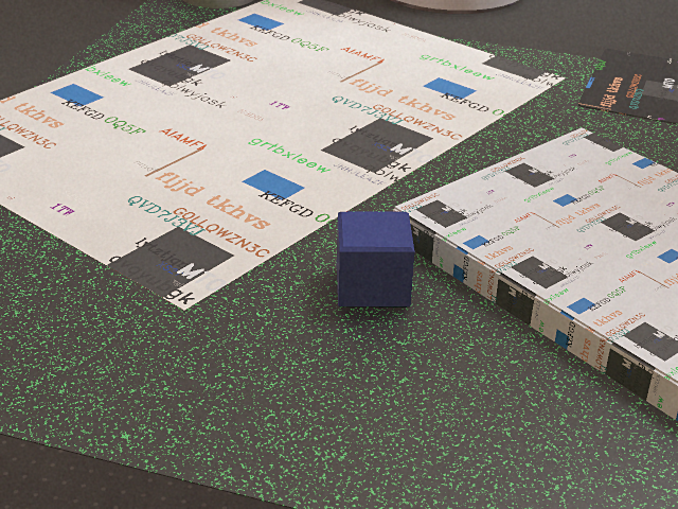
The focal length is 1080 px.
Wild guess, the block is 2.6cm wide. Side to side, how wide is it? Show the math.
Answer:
Distance from the camera ≈ 41.4 cm
Edges: (337, 259), (413, 259)
Size in the image = 413 - 337 = 76 px
Real size = distance from the camera × size in the image / focal length = 41.4 × 76 / 1080 = 2.9 cm
